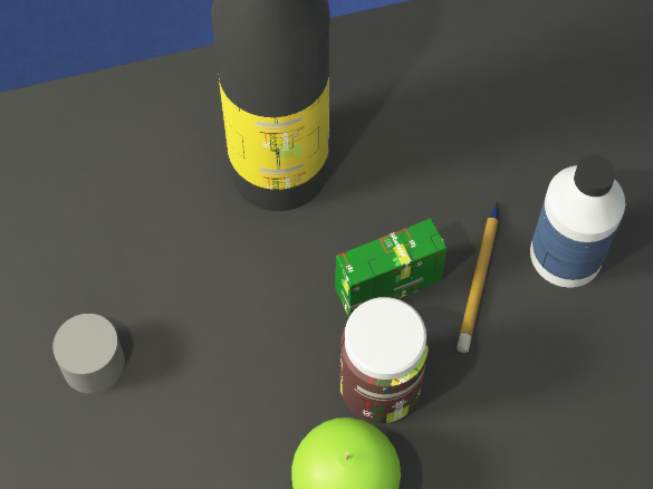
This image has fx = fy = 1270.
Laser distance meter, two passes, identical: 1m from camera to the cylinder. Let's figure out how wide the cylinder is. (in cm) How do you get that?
Depth ~ 100.0 cm (given)
Edges: (59, 367), (117, 340)
Size in pixels = sqrt((117 - 59)**2 + (367 - 340)**2) = 64 px
Real size = depth * size in pixels / focal length = 100.0 * 64 / 1270 = 5.0 cm
